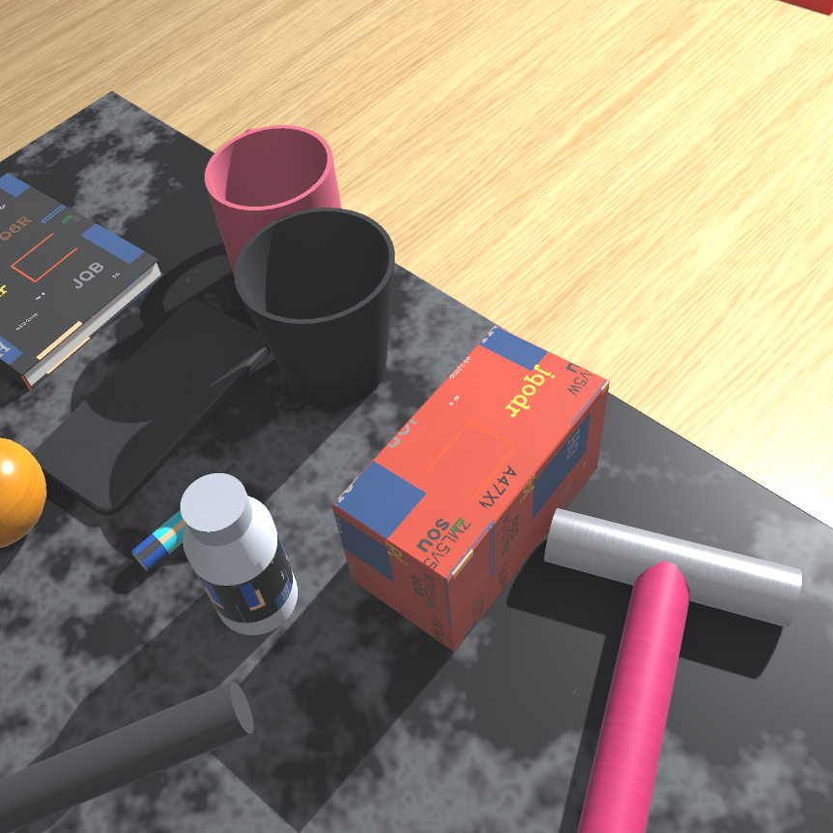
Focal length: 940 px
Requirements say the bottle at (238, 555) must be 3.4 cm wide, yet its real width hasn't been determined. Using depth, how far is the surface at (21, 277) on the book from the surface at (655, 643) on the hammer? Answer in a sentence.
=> As the crow flies, the surface at (21, 277) on the book to the surface at (655, 643) on the hammer is 46.1 cm.
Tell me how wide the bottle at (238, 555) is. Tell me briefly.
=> Width-wise, the bottle at (238, 555) comes in at 4.1 cm.
